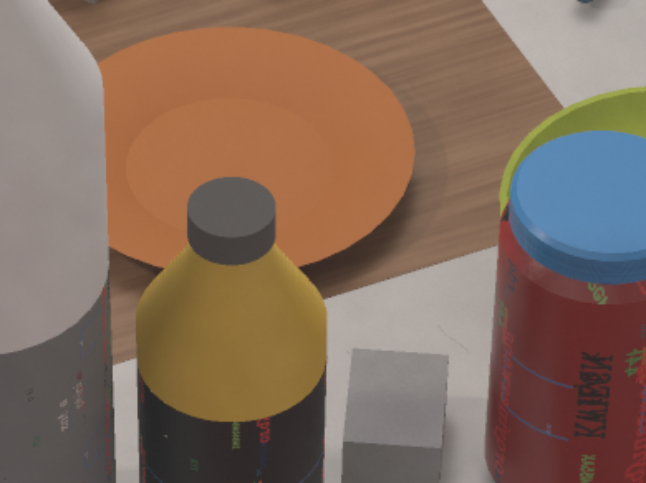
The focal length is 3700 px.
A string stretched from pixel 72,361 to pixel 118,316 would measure 0.7 feet.
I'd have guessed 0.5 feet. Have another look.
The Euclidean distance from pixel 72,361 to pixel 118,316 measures 0.7 feet.
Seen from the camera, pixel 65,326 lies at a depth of 4 feet.
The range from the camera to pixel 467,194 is 4.9 feet.
